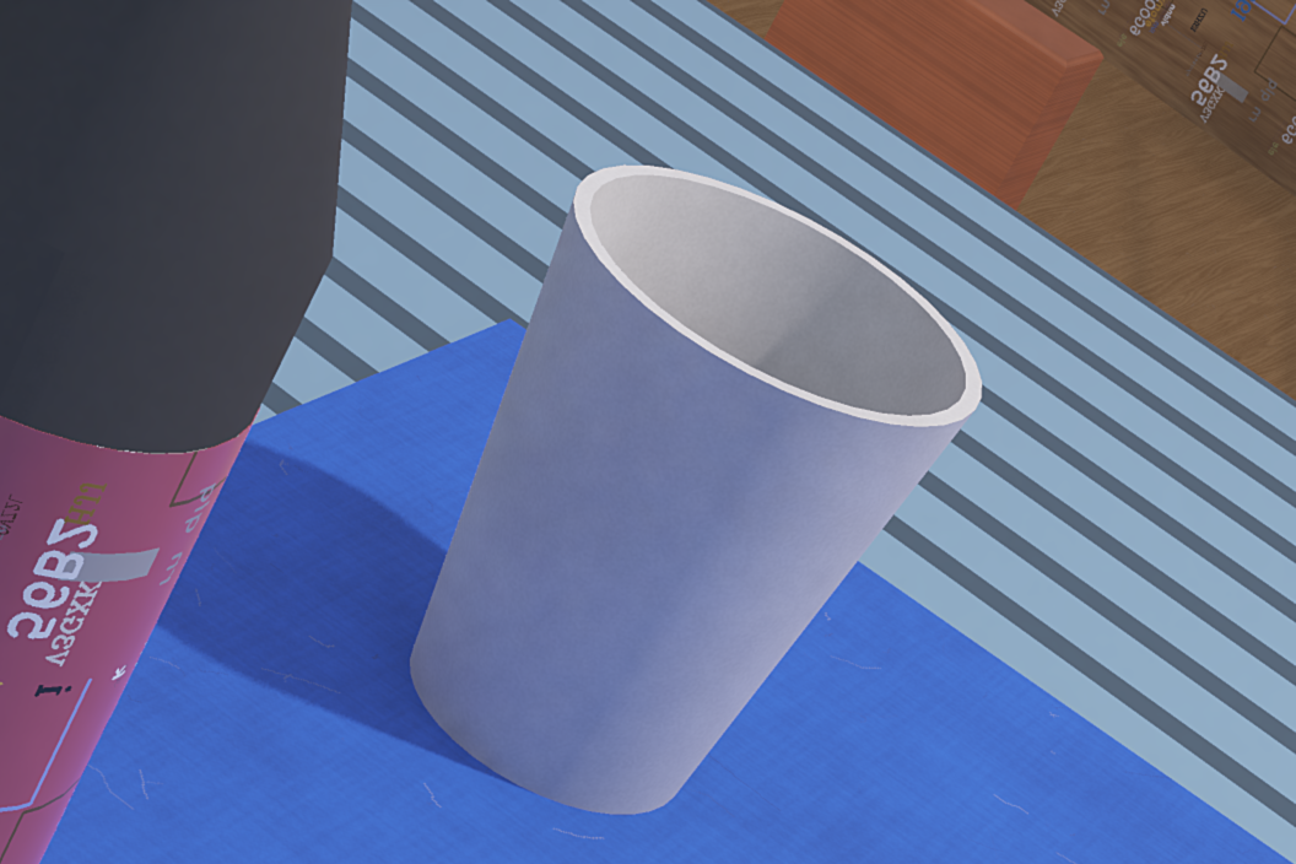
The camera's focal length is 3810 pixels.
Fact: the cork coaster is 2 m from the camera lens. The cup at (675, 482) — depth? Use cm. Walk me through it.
Actual size ≈ 11.2 cm
Opposite edges: (594, 811), (805, 218)
Size in pixels = √((805 − 594)² + (811 − 218)²) = 629 px
Distance from the camera = focal length × actual size / size in pixels = 3810 × 11.2 / 629 = 67.8 cm
